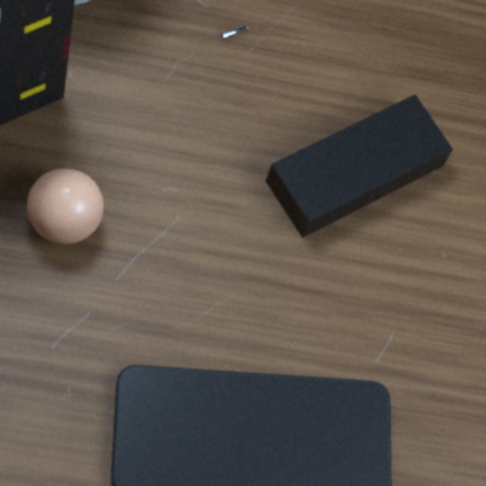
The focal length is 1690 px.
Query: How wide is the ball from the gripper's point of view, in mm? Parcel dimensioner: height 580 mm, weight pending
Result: 41
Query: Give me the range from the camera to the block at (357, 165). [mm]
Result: 1006
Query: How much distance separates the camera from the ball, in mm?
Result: 938
